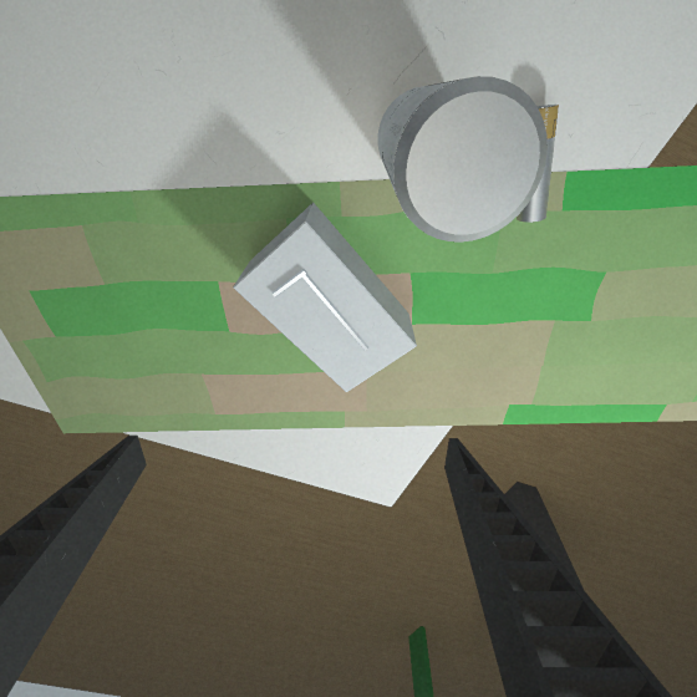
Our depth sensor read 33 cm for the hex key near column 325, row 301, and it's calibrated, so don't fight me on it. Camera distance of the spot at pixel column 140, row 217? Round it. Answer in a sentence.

The camera is separated from the spot at pixel column 140, row 217 by 37 cm.

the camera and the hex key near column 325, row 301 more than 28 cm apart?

yes

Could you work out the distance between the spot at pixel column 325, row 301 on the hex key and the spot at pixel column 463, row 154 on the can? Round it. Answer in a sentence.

The segment joining the spot at pixel column 325, row 301 on the hex key and the spot at pixel column 463, row 154 on the can has a length of 18 cm.

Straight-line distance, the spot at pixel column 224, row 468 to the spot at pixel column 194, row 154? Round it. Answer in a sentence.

The vector from the spot at pixel column 224, row 468 to the spot at pixel column 194, row 154 has a length of 218 cm.

